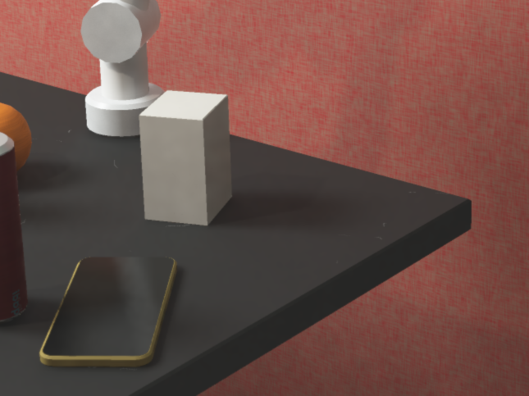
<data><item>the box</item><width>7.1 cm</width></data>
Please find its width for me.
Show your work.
Actual size = 7.1 cm (as stated)
No estimate is needed, so the answer is 7.1 cm.
